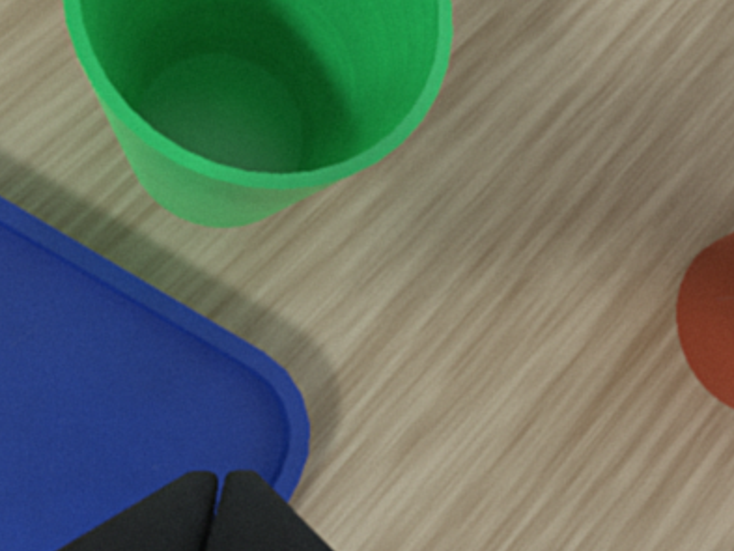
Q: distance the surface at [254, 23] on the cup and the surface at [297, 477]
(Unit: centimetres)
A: approx. 12.5 centimetres
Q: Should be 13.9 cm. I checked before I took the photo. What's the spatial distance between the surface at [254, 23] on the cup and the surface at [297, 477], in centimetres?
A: 13.9 centimetres
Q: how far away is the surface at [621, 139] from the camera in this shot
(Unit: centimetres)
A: approx. 30.4 centimetres
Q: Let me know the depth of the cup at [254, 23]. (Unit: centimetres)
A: approx. 24.4 centimetres
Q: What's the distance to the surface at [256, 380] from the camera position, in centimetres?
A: approx. 24.4 centimetres
